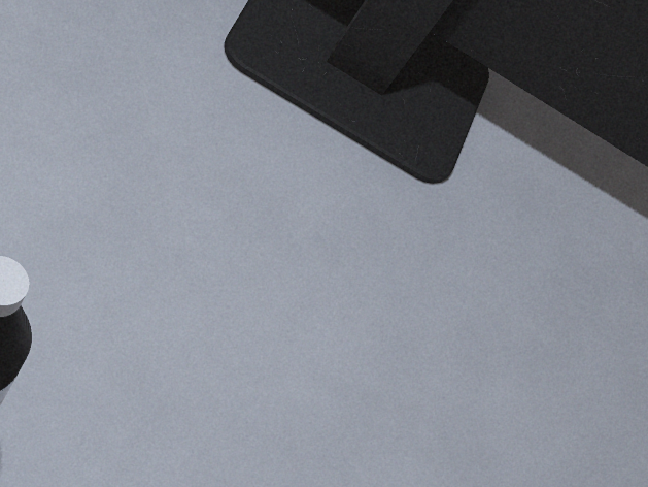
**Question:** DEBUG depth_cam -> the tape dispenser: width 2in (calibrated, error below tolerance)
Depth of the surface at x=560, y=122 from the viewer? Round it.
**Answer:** 51in

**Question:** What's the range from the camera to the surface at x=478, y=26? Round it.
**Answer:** 45in

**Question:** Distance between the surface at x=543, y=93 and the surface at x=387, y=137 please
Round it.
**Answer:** 5in

